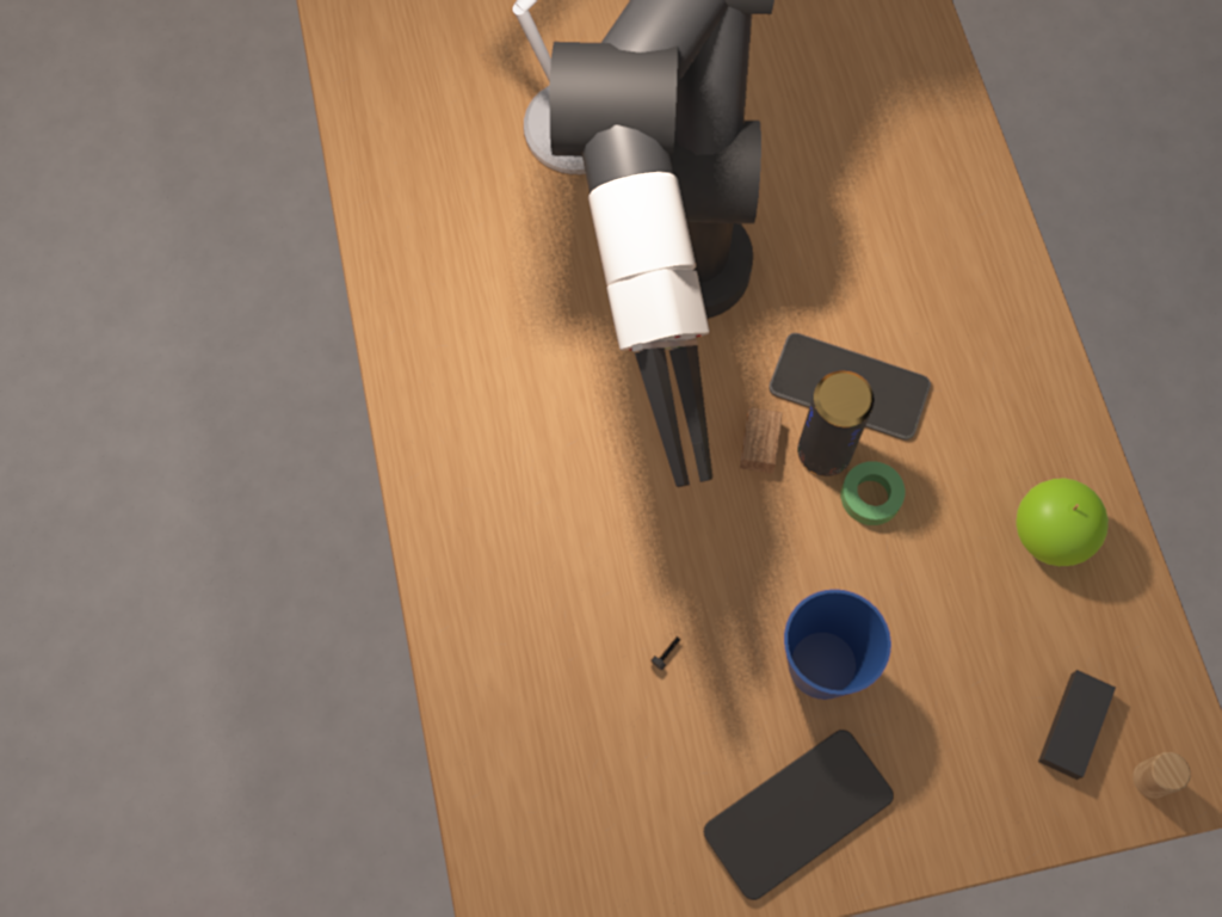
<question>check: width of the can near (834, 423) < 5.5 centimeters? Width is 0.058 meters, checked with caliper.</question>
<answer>no</answer>
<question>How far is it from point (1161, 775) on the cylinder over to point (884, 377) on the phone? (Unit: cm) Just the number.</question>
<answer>50.4</answer>
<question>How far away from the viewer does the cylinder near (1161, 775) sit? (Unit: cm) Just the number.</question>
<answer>136.1</answer>
